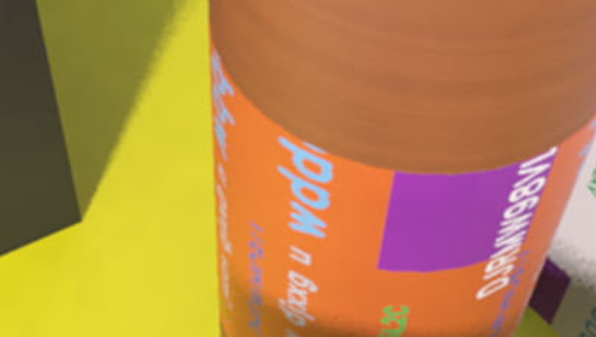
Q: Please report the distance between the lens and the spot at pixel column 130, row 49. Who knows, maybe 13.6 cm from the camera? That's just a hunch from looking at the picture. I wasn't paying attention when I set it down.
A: Roughly 42.7 cm from the viewpoint.
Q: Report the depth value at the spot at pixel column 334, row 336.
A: Estimated at 25.2 cm.
